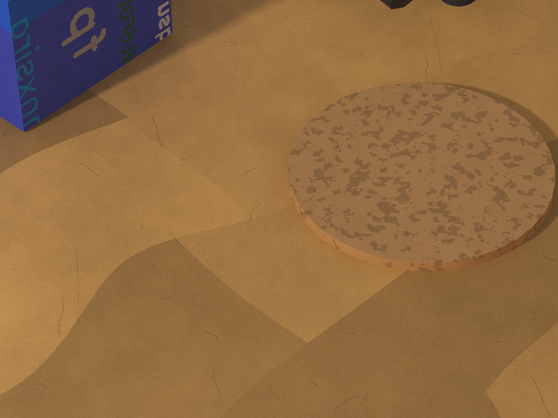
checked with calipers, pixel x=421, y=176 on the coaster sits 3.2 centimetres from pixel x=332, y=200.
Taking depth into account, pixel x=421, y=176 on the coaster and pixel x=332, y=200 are 3.2 centimetres apart.
